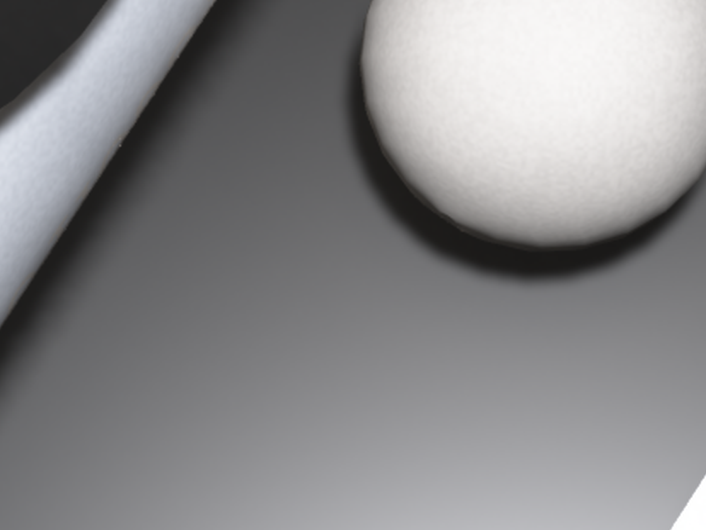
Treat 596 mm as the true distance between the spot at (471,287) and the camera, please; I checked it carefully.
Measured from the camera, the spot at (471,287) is 596 mm away.
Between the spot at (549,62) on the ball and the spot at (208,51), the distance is 58 mm.
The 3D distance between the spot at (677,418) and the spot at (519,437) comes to 18 mm.
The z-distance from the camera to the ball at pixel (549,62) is 559 mm.
